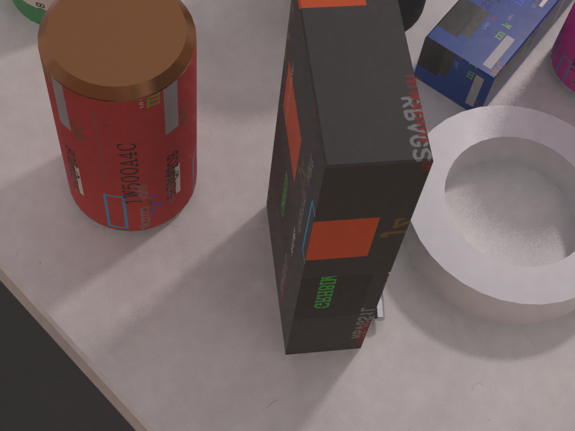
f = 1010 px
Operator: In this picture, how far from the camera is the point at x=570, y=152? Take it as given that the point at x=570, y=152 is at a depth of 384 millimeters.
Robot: 384 millimeters
